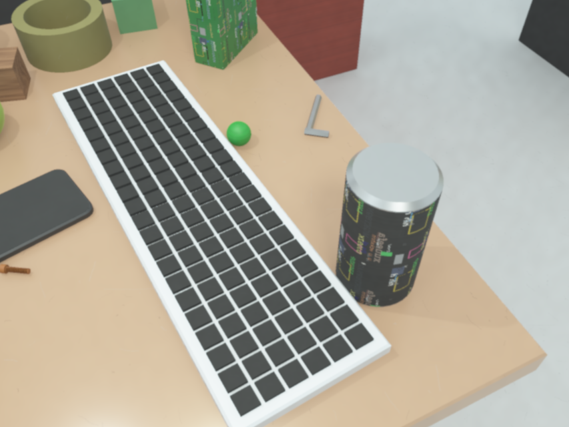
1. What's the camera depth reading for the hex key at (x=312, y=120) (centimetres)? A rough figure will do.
About 59 cm
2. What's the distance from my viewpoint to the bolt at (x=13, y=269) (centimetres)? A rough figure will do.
About 46 cm
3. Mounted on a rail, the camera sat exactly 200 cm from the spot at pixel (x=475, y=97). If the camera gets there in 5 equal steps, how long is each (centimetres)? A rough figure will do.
40 cm
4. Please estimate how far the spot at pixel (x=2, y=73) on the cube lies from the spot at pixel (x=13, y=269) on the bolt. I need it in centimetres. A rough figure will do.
About 25 cm
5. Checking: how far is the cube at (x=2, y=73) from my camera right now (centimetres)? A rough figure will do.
About 61 cm
